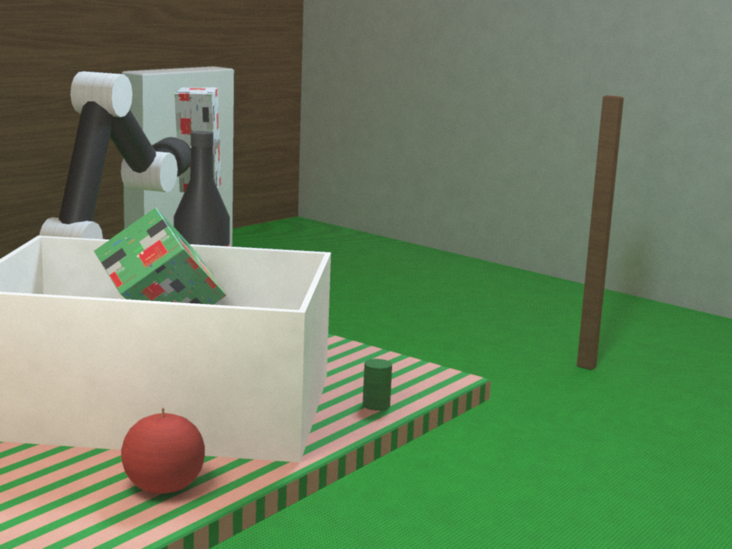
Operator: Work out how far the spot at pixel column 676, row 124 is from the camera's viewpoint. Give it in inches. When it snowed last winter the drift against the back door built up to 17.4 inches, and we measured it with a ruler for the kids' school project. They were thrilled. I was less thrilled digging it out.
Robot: about 161.4 inches
